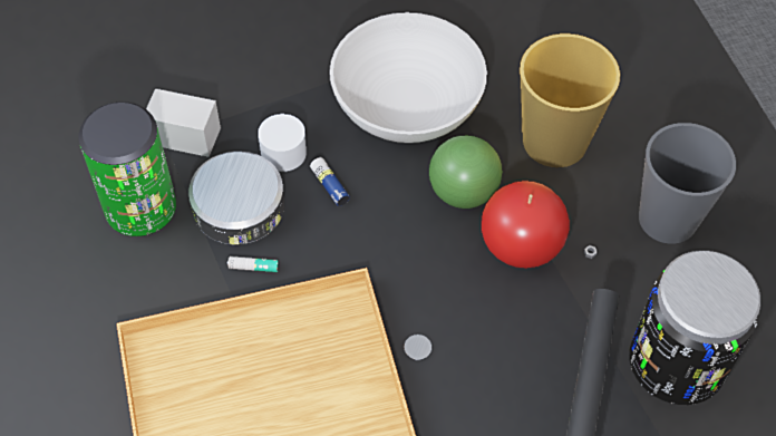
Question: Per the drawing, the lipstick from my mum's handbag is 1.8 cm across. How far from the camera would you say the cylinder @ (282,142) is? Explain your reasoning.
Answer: Actual size ~ 4.1 cm
Edge pixels: (260, 144), (305, 141)
Apparent size = sqrt((305 - 260)**2 + (144 - 141)**2) = 45 px
Focal length ~ 1180 px
Depth = focal length * actual size / apparent size = 1180 * 4.1 / 45 = 107.5 cm
